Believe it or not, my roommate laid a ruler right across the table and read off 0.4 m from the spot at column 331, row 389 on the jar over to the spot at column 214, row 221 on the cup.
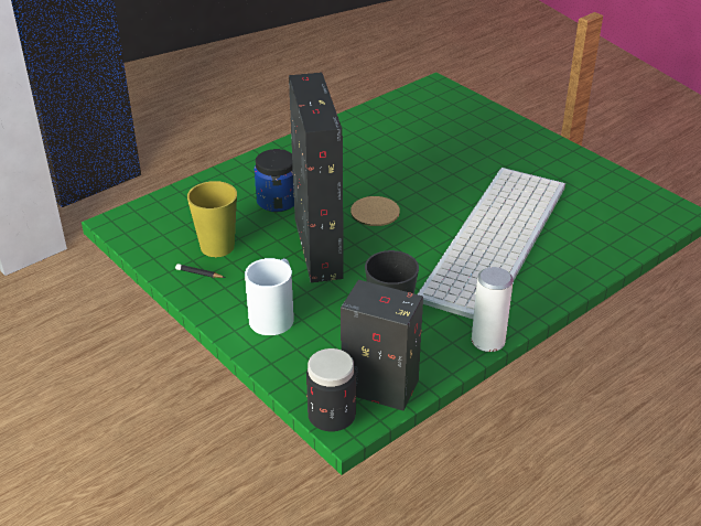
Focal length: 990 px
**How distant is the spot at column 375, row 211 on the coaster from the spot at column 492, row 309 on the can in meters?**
0.4 m

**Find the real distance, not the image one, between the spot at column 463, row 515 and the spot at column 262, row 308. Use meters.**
0.9 m

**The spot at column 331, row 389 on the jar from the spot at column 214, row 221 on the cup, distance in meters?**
0.4 m

